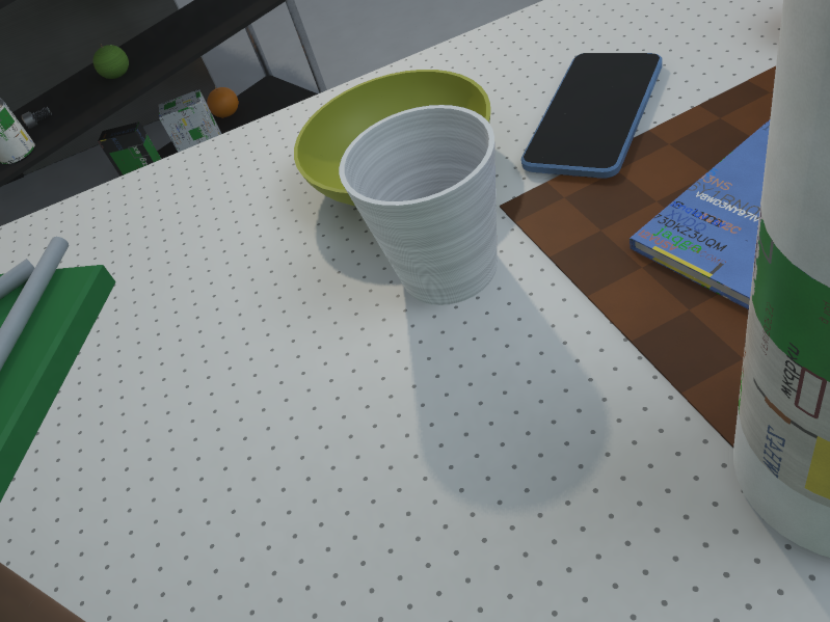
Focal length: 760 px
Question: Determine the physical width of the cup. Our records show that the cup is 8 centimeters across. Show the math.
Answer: True span = 8.0 cm, as given
Answer: 8.0 cm
